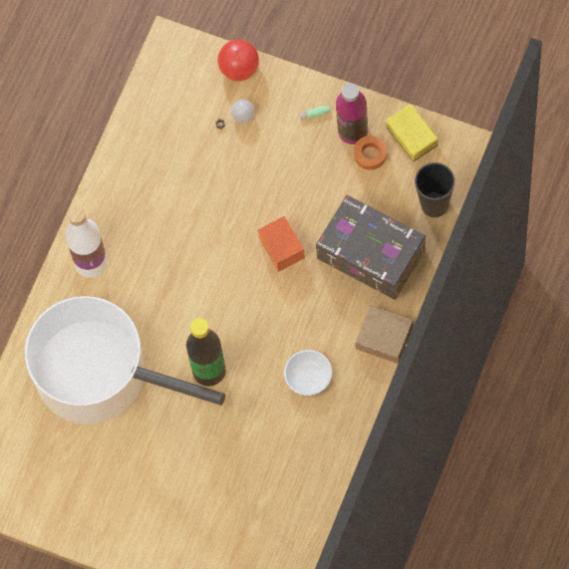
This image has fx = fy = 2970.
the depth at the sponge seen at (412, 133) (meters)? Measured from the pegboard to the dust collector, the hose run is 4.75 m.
5.37 m
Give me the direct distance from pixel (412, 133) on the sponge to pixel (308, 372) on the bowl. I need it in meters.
0.48 m
